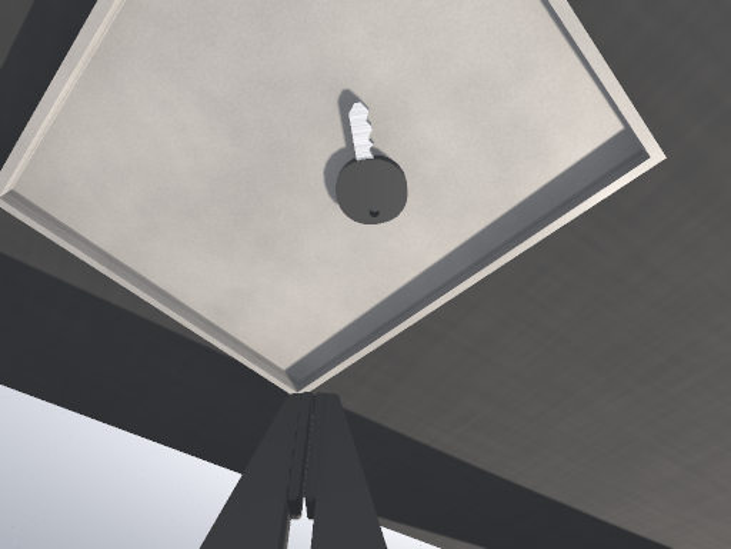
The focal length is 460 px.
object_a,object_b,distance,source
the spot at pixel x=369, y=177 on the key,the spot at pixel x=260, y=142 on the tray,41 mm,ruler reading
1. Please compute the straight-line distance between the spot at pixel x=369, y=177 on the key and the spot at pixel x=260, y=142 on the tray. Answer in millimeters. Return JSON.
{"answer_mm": 41}
